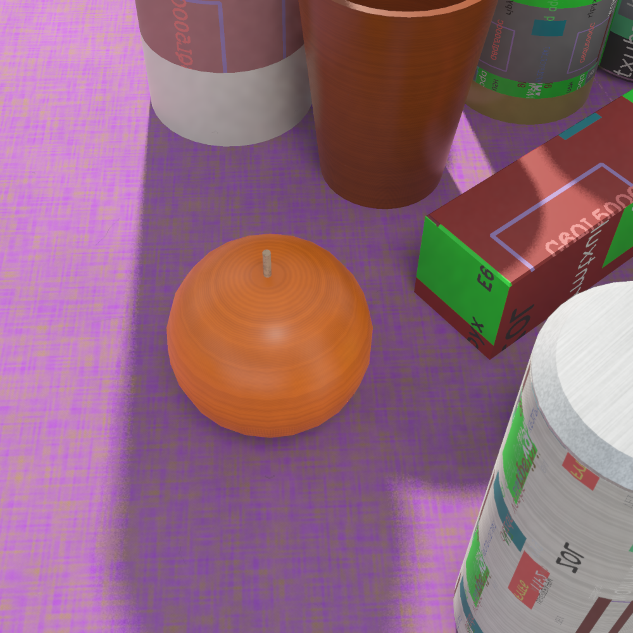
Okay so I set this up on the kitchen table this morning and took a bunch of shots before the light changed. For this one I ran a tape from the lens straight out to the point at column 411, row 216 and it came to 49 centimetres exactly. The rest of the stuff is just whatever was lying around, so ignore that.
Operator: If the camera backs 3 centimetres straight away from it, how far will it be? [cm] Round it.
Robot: That comes to 52 centimetres.
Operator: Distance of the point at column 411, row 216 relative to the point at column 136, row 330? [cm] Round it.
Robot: I get 15 centimetres.
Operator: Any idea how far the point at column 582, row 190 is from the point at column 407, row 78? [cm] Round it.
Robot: Straight line: 9 centimetres.
